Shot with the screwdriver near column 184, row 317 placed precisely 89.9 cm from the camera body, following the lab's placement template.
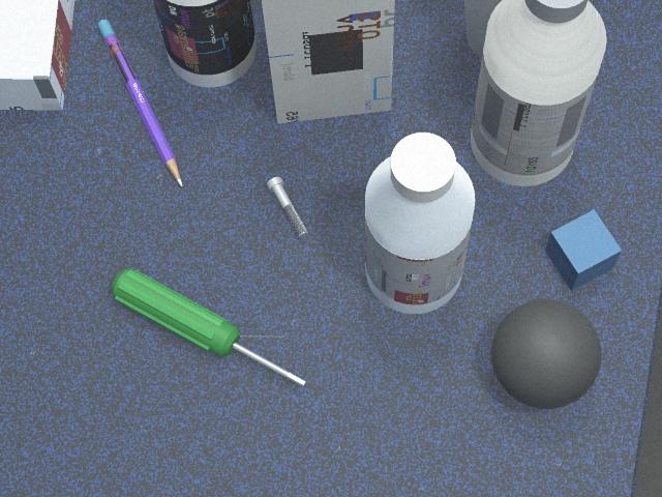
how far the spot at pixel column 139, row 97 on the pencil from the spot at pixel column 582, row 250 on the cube 32.6 cm
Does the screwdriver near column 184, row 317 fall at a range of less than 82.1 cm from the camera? No
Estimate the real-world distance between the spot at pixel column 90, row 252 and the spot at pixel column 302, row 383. 17.5 cm
